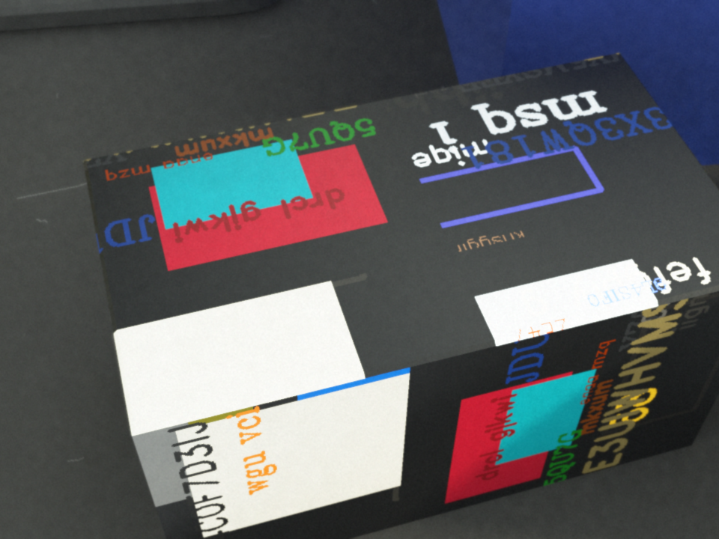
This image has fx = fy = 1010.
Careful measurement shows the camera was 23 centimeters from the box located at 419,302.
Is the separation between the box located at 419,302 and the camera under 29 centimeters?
Yes
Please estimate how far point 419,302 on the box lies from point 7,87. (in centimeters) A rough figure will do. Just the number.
24
